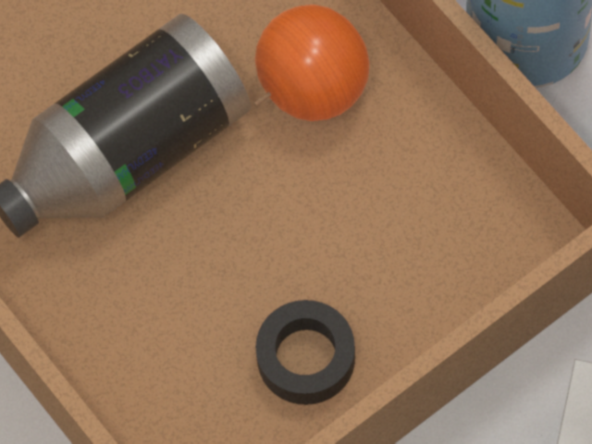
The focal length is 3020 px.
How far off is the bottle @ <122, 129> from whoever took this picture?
1.61 m
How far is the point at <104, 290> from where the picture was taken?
1.64 m
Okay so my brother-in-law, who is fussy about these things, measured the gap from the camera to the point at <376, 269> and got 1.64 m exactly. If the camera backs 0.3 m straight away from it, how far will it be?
1.94 m
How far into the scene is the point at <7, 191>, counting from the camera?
1.61 m
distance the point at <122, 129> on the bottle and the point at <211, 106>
0.05 m
